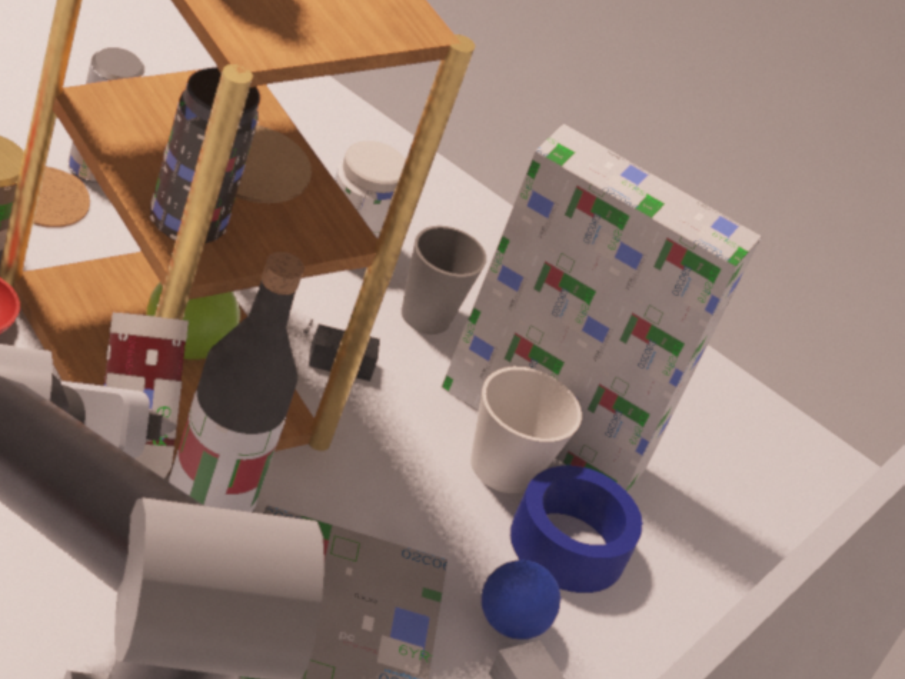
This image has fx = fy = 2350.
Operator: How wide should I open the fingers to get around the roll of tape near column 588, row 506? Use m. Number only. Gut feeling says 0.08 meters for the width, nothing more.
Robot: 0.1
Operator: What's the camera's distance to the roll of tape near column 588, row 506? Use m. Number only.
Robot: 2.09
